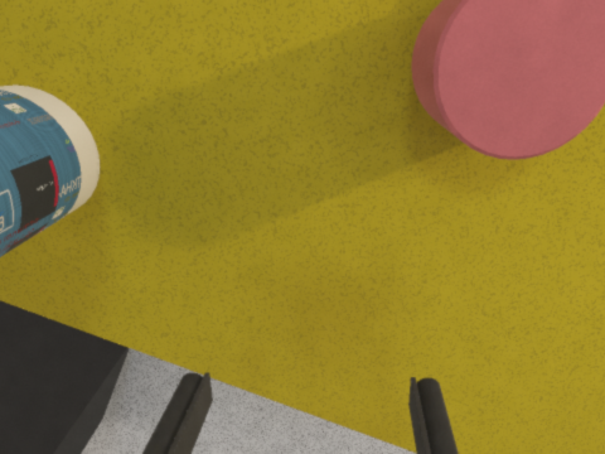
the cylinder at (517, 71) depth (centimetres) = 12.9
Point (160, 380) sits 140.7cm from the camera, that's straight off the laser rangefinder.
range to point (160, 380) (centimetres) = 140.7
